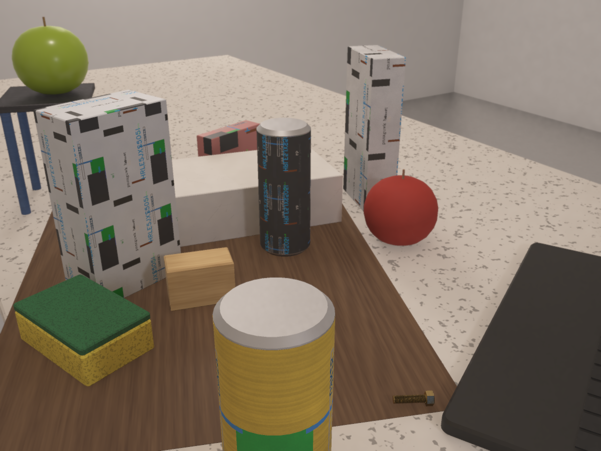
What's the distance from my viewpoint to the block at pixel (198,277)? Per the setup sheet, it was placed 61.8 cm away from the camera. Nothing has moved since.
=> 61.8 cm
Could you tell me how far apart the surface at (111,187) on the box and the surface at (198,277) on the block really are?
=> ~12.2 cm
